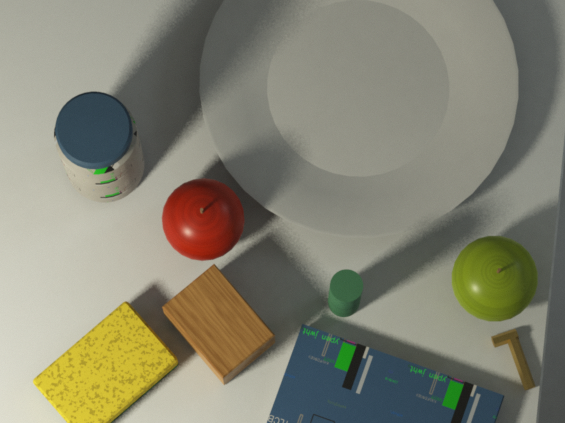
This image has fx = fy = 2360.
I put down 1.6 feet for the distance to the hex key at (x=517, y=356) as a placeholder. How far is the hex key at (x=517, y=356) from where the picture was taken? 6.1 feet.
